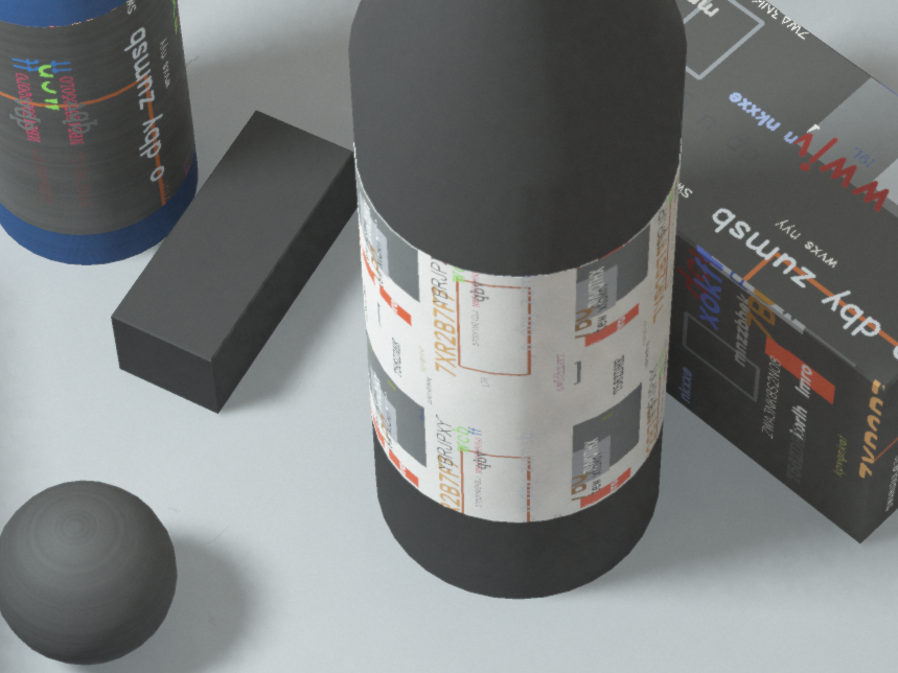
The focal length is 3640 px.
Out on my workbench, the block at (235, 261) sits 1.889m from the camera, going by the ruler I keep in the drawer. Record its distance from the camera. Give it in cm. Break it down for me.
Depth ~ 188.9 cm (from the question)
Answer: 188.9 cm
